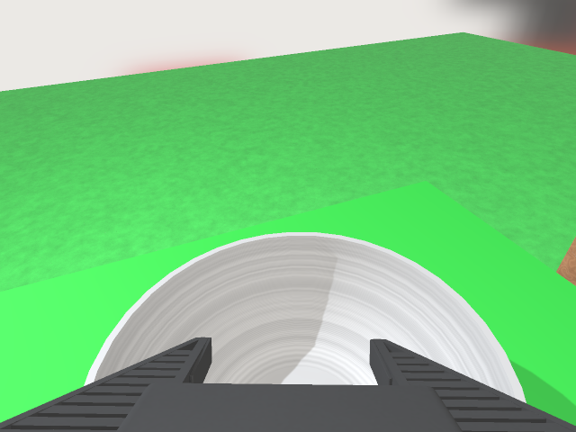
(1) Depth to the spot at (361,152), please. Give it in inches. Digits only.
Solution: 90.1
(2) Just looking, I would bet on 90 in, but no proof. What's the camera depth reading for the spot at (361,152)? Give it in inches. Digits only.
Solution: 90.1
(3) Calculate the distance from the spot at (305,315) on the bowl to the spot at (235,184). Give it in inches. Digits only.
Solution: 73.8
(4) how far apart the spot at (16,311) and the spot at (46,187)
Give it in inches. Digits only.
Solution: 87.5
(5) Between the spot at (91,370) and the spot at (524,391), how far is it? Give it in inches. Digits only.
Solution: 7.5
